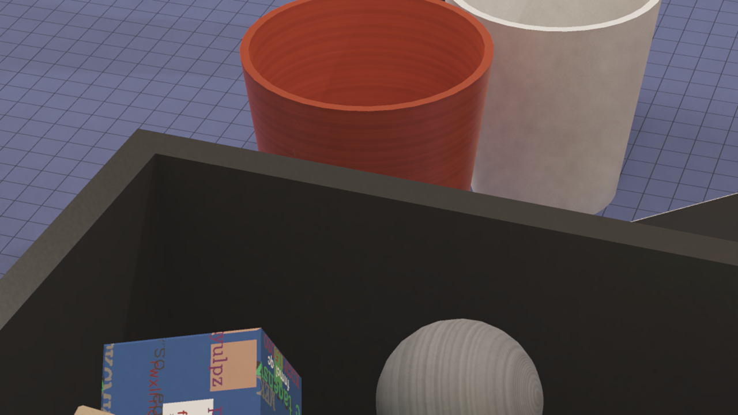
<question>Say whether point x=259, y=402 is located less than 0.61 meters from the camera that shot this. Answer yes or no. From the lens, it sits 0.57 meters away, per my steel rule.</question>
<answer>Yes</answer>
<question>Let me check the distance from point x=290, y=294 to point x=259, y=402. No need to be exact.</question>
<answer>0.17 meters</answer>
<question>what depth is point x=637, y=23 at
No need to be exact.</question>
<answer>0.9 meters</answer>
